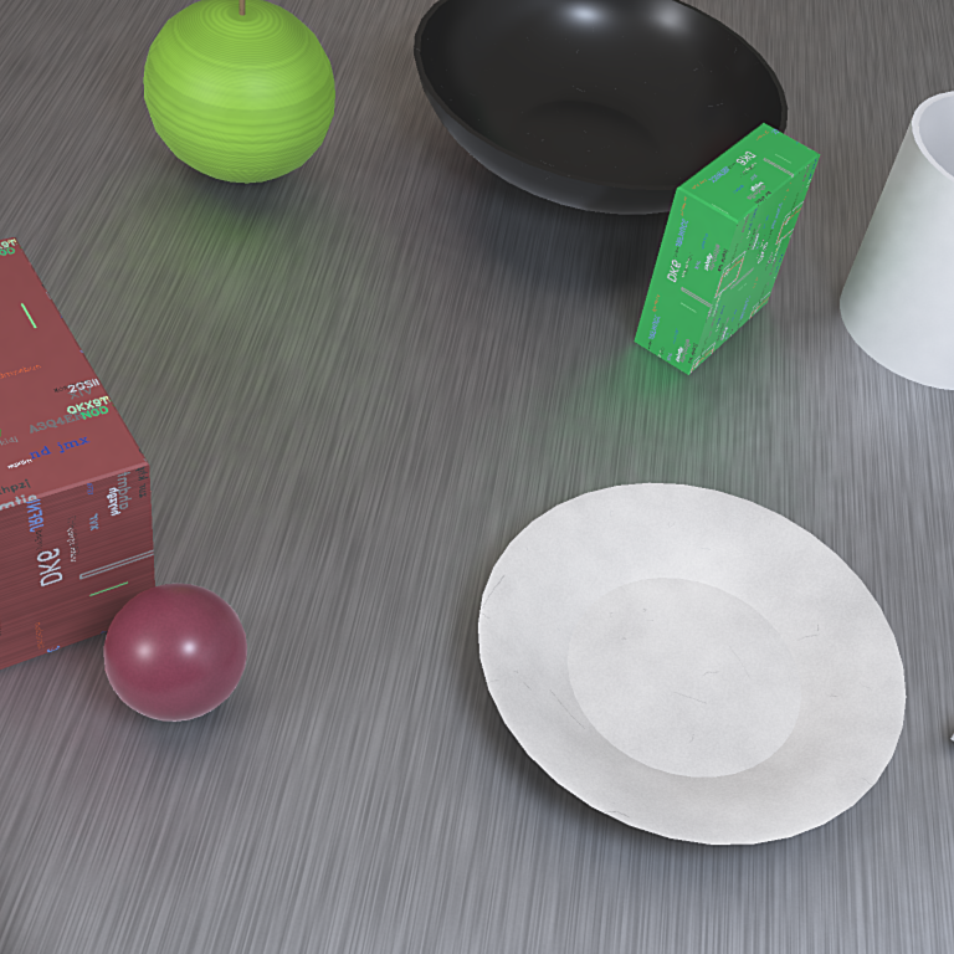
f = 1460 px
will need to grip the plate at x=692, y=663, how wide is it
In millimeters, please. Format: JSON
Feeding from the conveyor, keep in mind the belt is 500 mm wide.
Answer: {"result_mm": 149}
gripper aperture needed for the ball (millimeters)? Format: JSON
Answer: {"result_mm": 41}
